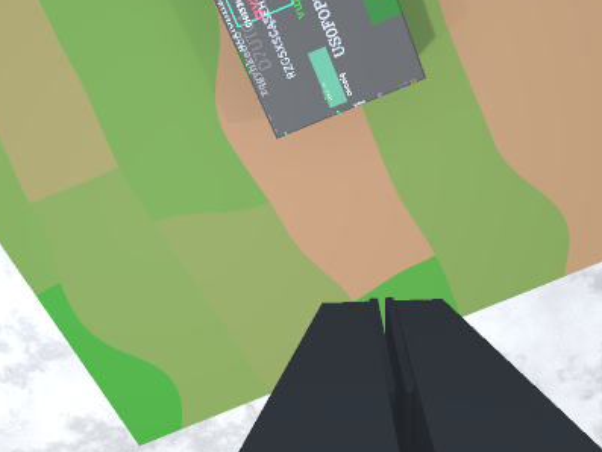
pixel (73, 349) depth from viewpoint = 14.8 in.
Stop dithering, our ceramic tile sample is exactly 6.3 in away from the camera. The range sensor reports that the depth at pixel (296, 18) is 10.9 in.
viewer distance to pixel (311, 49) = 11.1 in.
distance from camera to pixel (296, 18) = 10.9 in.
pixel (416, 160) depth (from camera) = 13.2 in.
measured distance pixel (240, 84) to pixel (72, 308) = 5.6 in.
